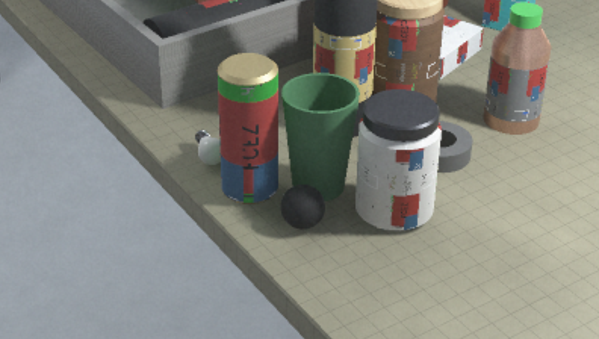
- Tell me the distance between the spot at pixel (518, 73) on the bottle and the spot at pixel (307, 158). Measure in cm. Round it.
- 24 centimeters.
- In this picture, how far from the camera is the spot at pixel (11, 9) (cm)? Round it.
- 132 centimeters.
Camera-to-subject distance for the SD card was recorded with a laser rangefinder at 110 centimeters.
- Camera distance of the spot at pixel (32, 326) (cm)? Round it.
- 218 centimeters.
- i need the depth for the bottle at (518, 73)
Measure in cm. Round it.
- 106 centimeters.
